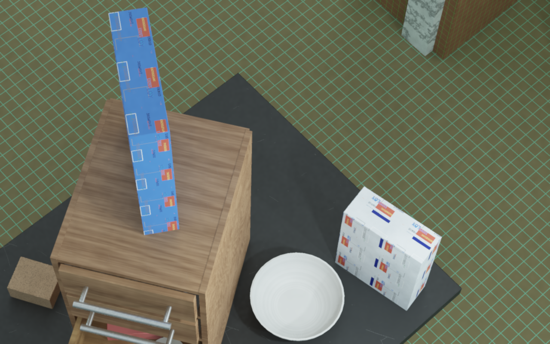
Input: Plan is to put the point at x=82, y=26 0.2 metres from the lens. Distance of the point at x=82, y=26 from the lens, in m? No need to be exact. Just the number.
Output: 3.5
